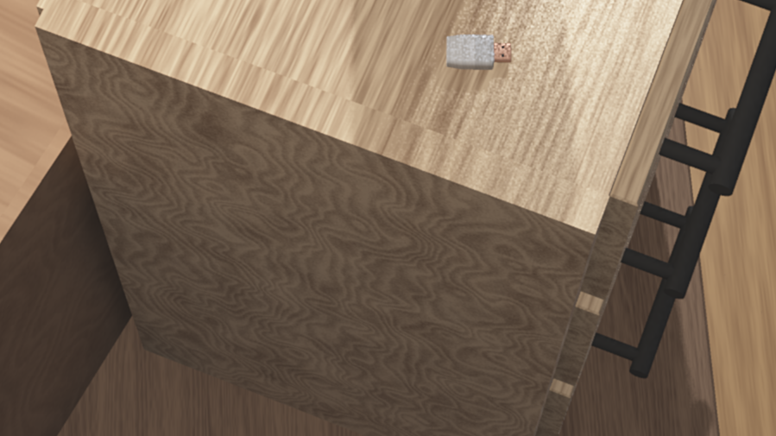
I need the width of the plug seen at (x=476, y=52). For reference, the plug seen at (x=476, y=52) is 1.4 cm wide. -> 1.4 cm
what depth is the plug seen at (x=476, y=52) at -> 77.3 cm
